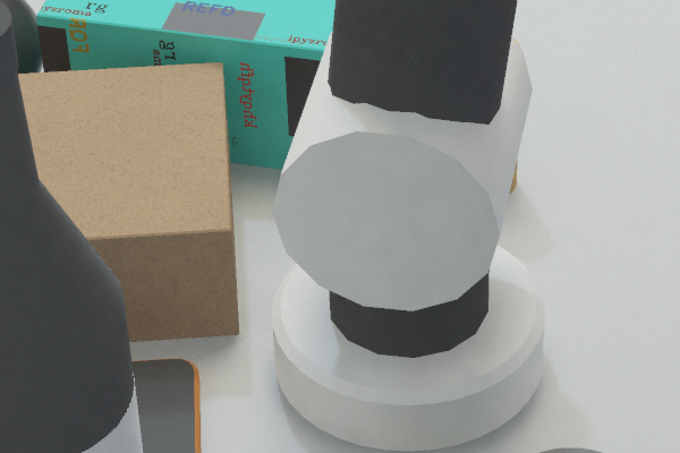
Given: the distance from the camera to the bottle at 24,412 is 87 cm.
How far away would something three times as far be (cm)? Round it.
261 cm.
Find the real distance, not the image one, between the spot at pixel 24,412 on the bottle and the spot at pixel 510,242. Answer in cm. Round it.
Approx. 46 cm.
